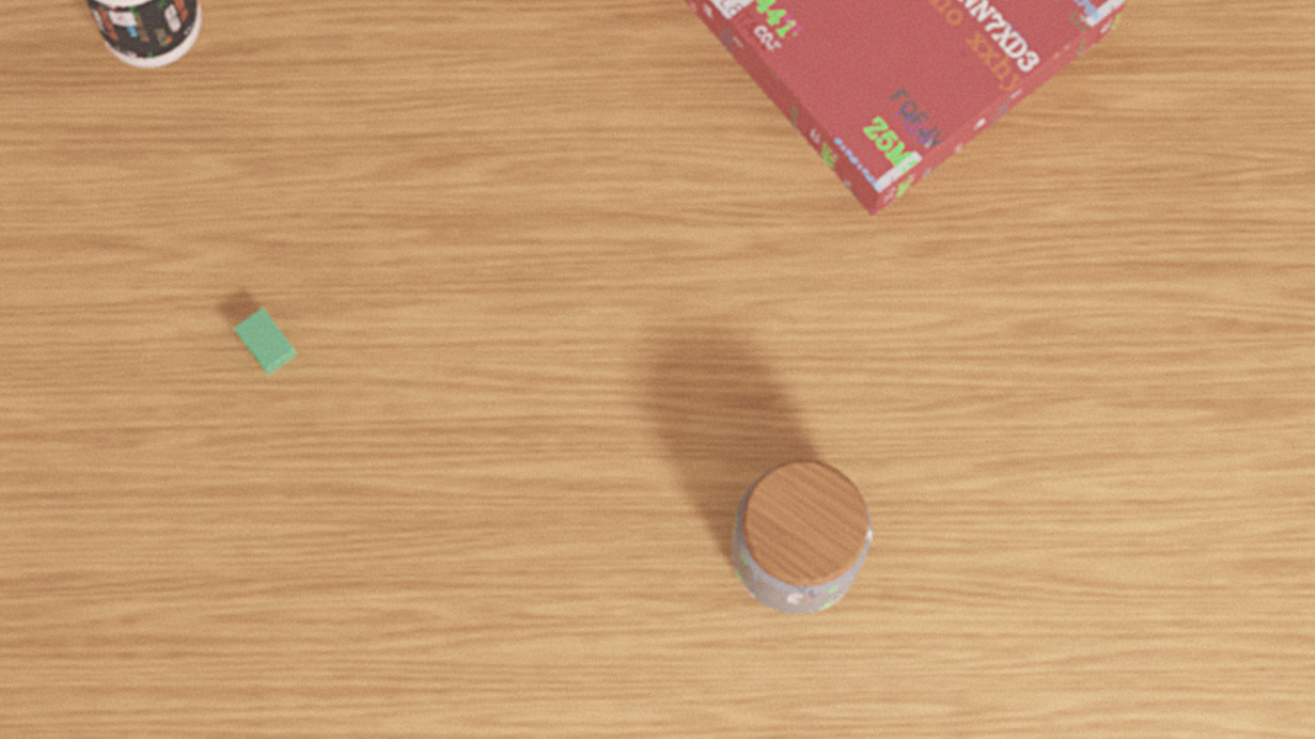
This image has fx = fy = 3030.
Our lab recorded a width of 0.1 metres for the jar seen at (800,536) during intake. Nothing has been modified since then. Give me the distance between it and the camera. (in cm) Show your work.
Real size: about 10.0 cm (your figure)
Opposite edges: (736, 515), (862, 557)
Size in the image = sqrt((862 - 736)^2 + (557 - 515)^2) = 133 px
Distance from the camera = focal length * real size / size in the image = 3030 * 10.0 / 133 = 227.8 cm
